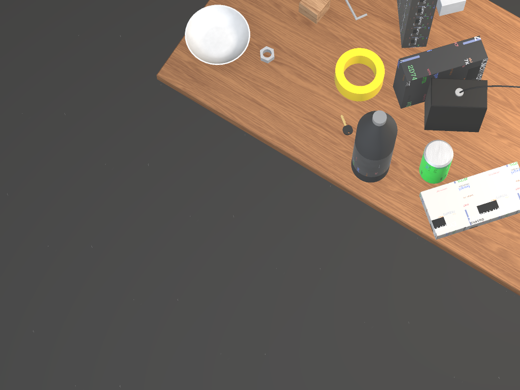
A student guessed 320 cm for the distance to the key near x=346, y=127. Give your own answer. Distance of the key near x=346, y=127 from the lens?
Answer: 398 cm
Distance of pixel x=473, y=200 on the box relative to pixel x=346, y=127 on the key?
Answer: 34 cm
